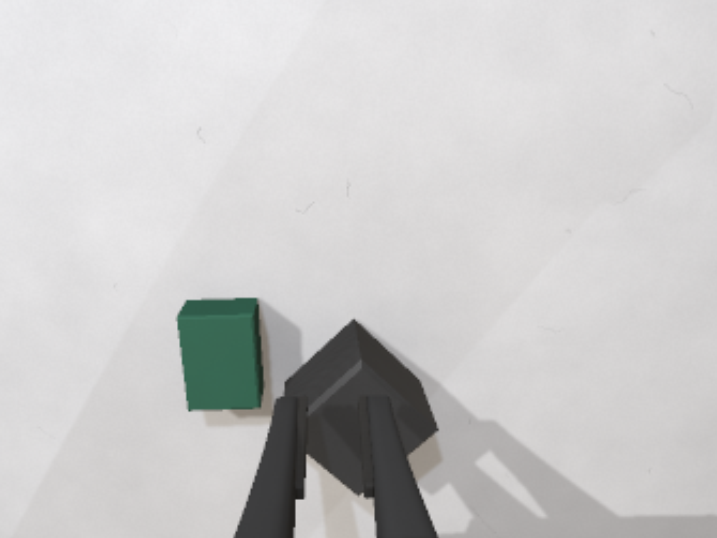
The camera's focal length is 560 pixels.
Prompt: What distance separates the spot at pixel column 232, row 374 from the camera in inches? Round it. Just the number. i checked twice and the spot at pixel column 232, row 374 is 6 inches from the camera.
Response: 6

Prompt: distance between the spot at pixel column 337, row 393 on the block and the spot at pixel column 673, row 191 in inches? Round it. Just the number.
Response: 4

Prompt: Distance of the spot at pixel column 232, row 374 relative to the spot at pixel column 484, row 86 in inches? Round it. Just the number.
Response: 4

